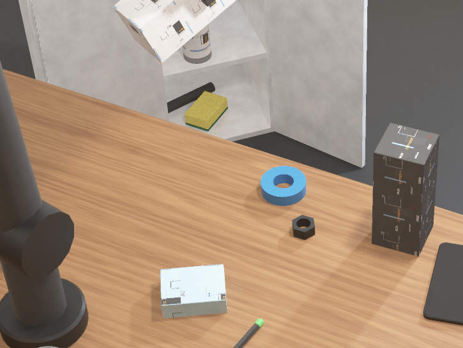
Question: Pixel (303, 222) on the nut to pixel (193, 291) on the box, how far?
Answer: approx. 22 cm

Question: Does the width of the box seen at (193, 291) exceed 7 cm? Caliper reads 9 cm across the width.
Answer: yes

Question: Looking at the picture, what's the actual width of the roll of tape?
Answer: approx. 7 cm

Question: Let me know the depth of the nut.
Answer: approx. 190 cm

